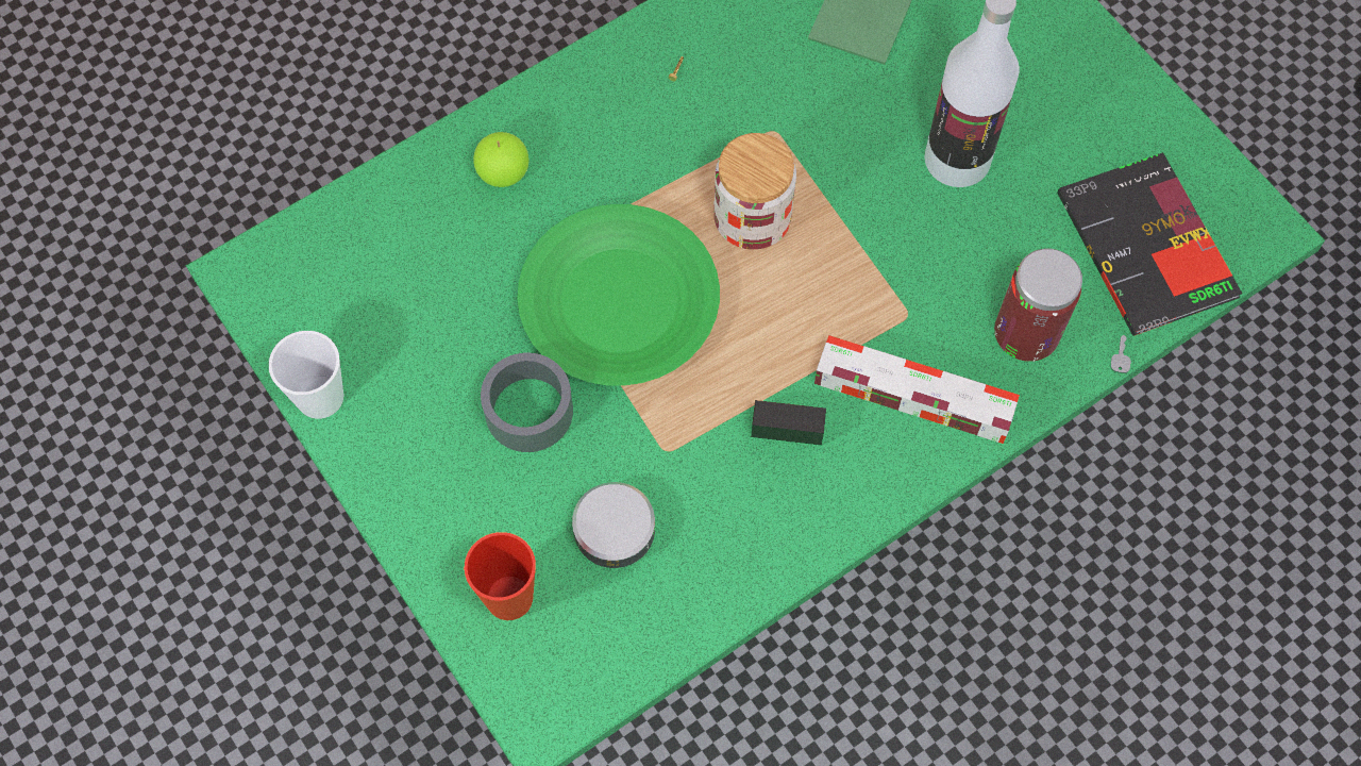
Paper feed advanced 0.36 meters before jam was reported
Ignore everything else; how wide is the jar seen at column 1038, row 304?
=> 0.07 meters
